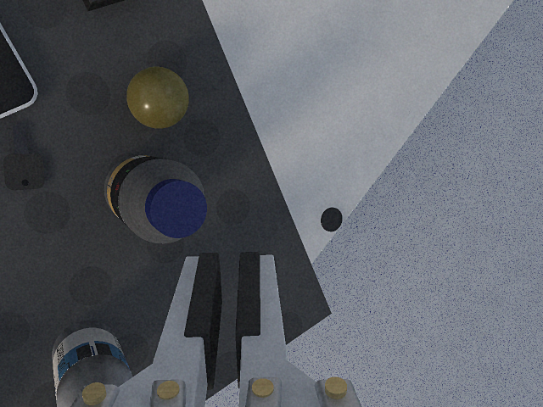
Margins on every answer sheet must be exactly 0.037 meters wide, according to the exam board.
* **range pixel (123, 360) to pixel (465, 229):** 1.22 meters.
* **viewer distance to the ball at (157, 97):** 0.304 meters.
